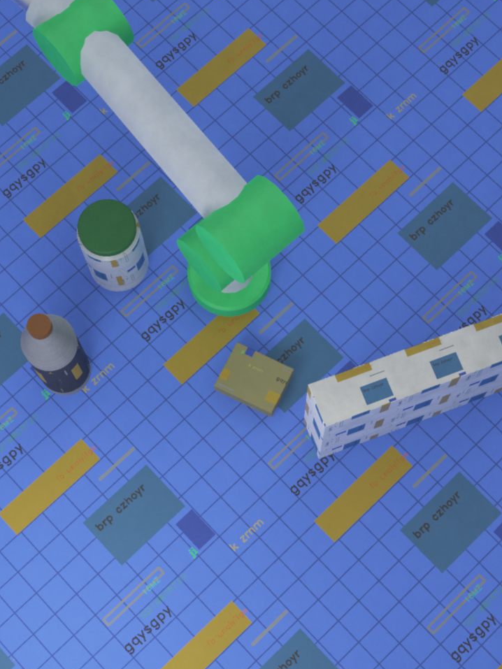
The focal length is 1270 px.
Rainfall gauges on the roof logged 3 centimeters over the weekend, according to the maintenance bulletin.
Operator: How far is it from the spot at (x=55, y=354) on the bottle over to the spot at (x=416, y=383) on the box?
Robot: 45 centimeters
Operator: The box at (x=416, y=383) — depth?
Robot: 154 centimeters
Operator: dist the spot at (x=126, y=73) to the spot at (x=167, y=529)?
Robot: 60 centimeters
